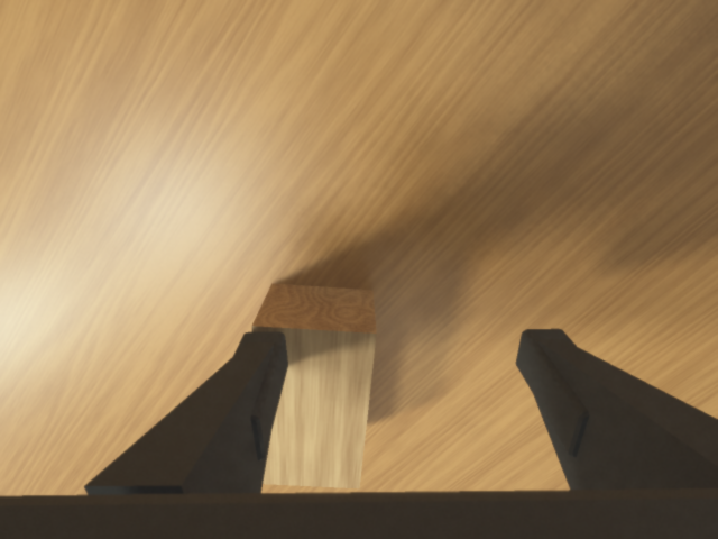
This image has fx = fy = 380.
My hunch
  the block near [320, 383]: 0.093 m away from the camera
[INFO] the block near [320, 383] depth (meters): 0.095
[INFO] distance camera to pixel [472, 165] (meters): 0.095
